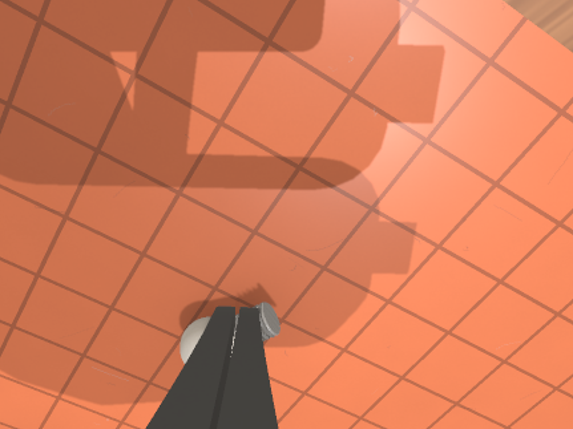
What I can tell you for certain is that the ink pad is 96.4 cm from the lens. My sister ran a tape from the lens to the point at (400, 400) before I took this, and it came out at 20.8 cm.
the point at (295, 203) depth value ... 16.4 cm
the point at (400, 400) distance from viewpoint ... 20.8 cm
